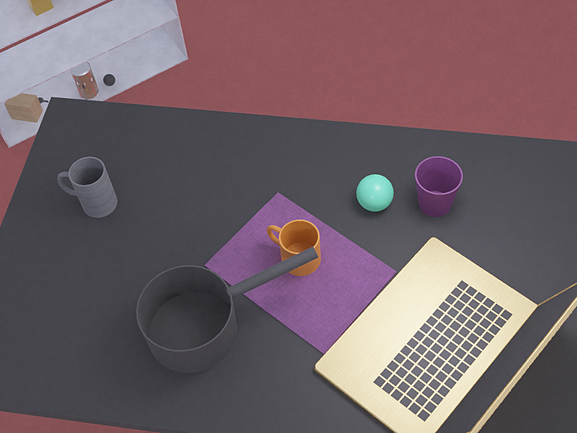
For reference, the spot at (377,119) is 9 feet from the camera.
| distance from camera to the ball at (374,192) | 5 feet |
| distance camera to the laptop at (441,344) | 5 feet |
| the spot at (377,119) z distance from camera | 9 feet |
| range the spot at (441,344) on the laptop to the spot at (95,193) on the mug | 2 feet |
